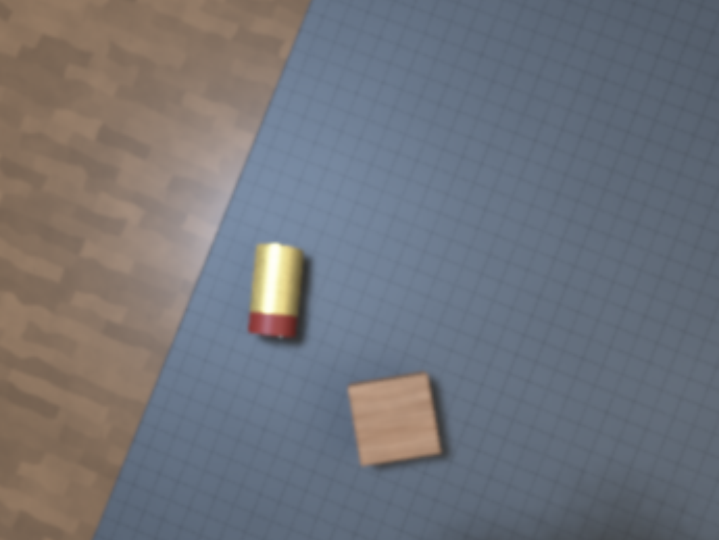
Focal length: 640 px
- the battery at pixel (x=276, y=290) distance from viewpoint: 42.6 centimeters
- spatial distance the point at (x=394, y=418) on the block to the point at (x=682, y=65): 32.2 centimeters
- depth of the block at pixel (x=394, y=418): 41.1 centimeters
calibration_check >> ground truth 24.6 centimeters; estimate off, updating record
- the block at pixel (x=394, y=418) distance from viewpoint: 24.6 centimeters
